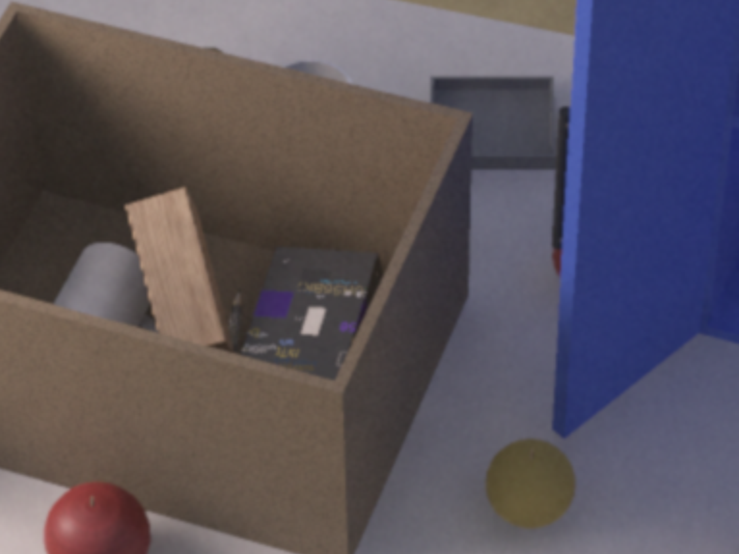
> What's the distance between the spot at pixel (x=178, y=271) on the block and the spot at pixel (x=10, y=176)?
0.7 ft
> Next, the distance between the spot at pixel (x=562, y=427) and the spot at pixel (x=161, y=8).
2 ft
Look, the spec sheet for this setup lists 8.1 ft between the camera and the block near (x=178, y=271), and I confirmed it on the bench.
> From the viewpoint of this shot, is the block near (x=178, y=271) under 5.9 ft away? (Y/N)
N
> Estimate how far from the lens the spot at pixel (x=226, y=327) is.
8.2 ft
